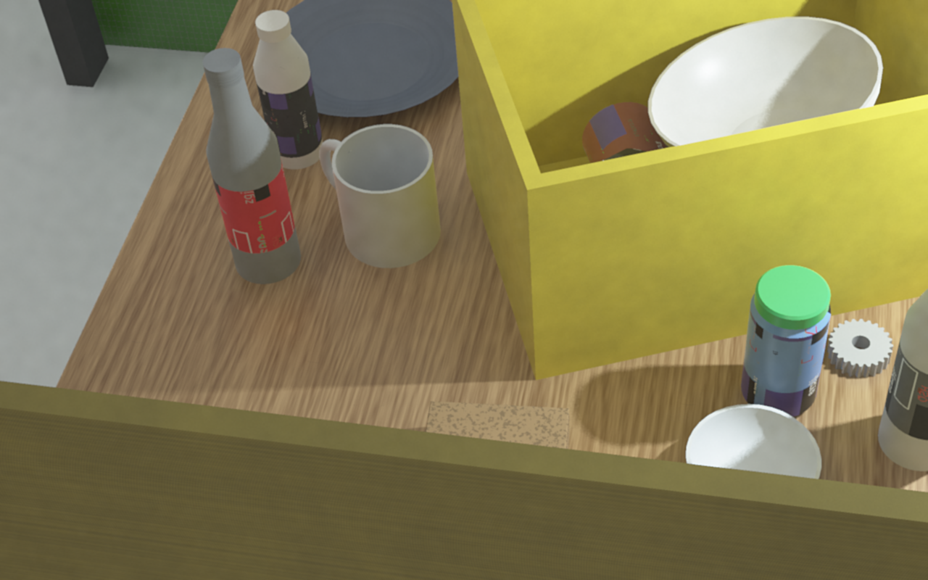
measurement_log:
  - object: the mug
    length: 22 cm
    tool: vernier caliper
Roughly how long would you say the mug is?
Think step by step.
Actual span = 22.0 cm, as given
Answer: 22.0 cm
